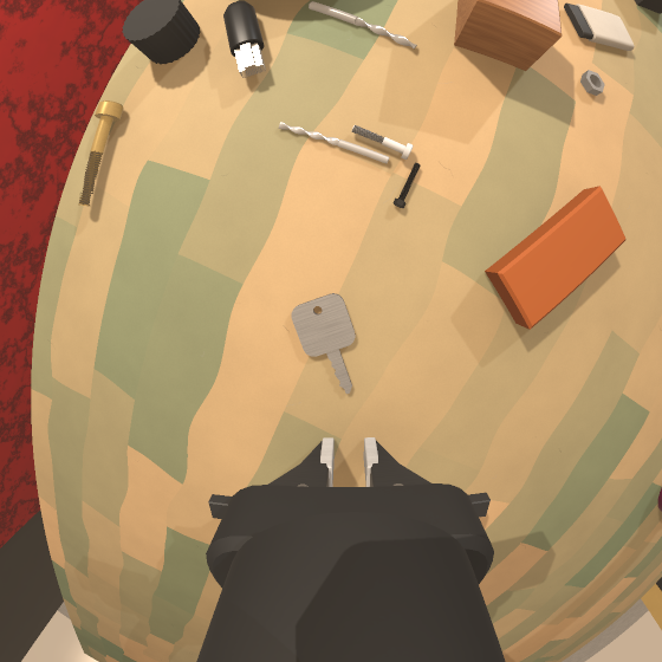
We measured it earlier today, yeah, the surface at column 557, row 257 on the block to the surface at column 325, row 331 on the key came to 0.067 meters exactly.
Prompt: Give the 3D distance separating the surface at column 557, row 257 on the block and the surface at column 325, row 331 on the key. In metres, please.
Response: 0.067 meters

